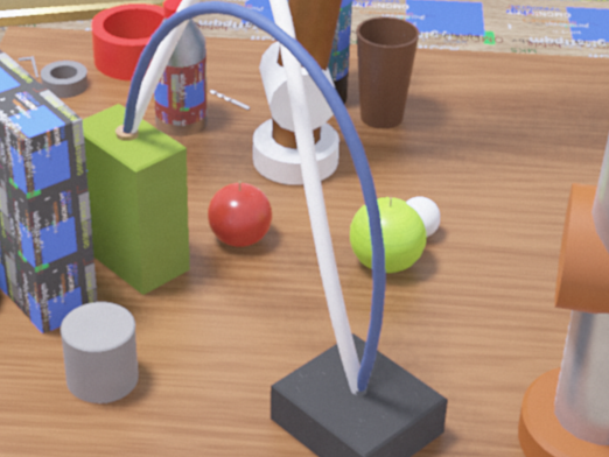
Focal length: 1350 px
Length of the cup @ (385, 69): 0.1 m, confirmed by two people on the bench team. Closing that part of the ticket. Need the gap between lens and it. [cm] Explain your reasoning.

Actual size = 10.0 cm (your figure)
Endpoints: (387, 16), (387, 128)
Apparent size = 128 − 16 = 112 px
Distance = focal length × actual size / apparent size = 1350 × 10.0 / 112 = 120.5 cm
